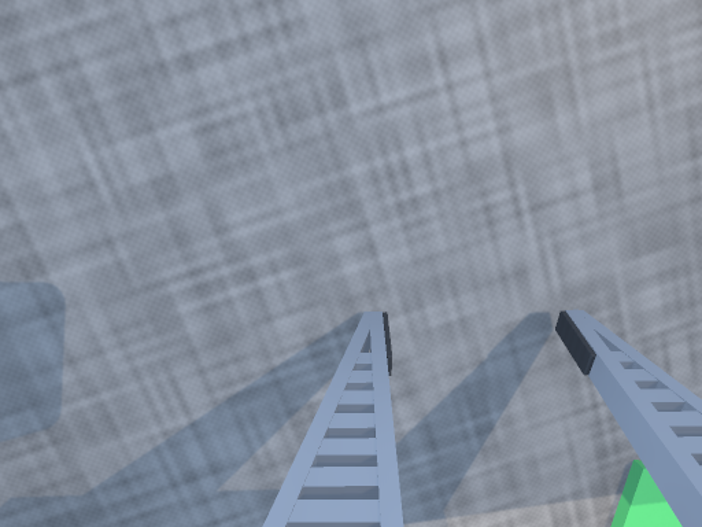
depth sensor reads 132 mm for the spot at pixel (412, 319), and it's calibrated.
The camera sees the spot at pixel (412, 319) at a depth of 132 mm.
